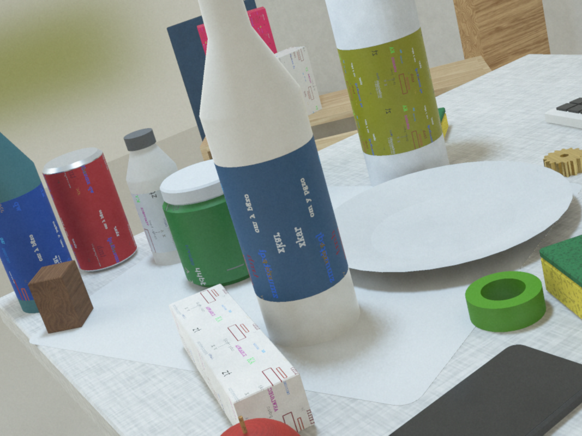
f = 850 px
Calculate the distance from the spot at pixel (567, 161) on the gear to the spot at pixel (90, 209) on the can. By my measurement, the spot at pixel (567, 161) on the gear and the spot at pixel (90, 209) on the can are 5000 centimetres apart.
About 47.8 centimetres, going by the photo. Is 5000 centimetres a typo?

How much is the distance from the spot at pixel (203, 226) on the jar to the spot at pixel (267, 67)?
21.6 centimetres

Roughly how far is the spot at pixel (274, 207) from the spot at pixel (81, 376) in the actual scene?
23.2 centimetres

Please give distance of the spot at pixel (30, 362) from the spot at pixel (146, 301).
233.1 centimetres

